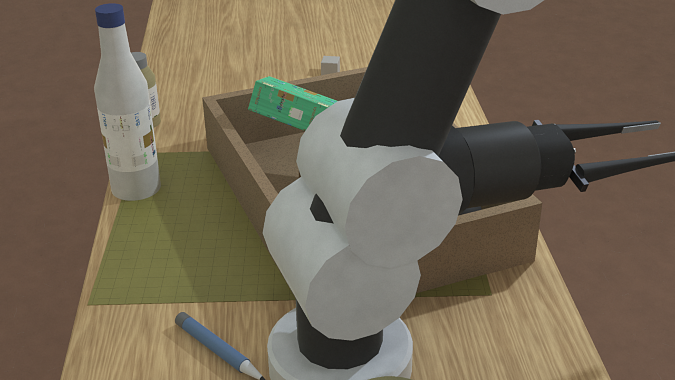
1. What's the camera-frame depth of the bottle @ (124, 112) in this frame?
Approximately 1031mm.
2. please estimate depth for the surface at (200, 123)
Approximately 1260mm.
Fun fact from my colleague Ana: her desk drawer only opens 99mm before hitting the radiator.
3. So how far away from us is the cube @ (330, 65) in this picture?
Approximately 1367mm.
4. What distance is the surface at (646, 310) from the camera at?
Approximately 2018mm.
